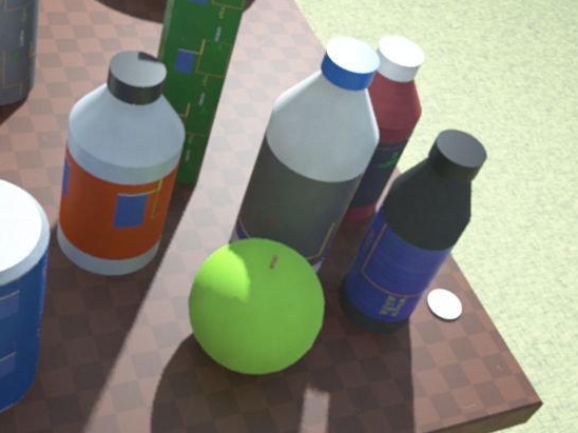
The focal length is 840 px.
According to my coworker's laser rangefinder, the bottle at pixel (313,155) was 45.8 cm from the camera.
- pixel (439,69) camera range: 213.9 cm.
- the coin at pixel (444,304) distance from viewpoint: 56.2 cm.
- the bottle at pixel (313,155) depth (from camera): 45.8 cm.
